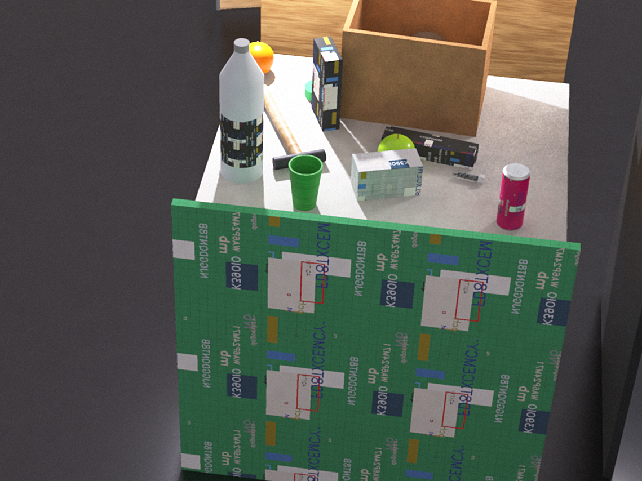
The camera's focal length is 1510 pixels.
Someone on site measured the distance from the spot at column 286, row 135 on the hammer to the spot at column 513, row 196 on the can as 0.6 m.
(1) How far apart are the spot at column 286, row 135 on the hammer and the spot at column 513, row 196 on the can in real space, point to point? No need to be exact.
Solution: 0.6 m
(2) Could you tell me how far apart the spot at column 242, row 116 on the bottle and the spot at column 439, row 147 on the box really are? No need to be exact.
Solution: about 0.5 m
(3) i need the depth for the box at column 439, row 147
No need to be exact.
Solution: about 3.6 m
